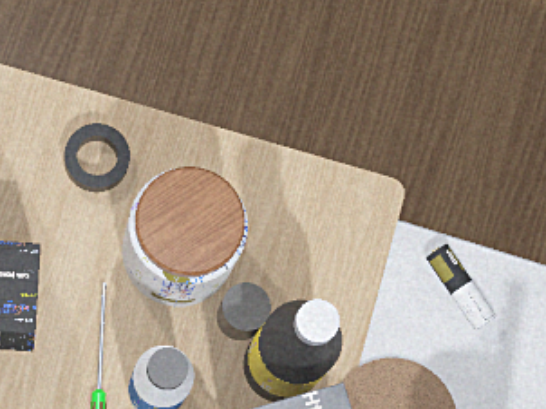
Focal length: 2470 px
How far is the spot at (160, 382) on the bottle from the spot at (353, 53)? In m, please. 0.97 m
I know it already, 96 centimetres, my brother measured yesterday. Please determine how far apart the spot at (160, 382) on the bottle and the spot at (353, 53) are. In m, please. 0.96 m
